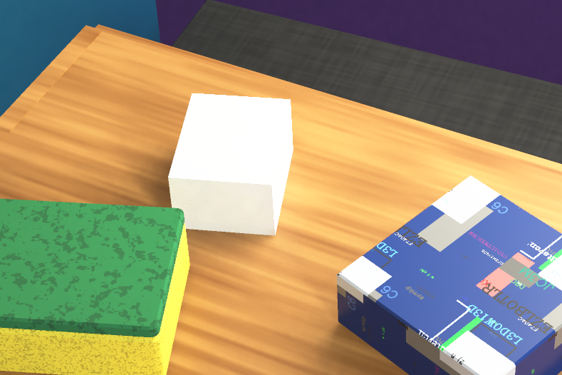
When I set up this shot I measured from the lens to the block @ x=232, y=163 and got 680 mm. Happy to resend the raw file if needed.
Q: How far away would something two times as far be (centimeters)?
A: 136 centimeters
